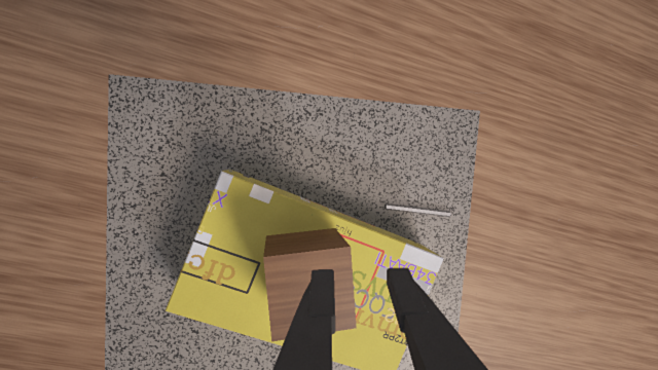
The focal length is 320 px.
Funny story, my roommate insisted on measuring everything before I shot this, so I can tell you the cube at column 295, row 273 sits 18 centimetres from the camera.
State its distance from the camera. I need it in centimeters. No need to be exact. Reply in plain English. That's 18 centimetres.
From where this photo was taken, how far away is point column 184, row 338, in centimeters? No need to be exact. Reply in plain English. The depth is 26 centimetres.
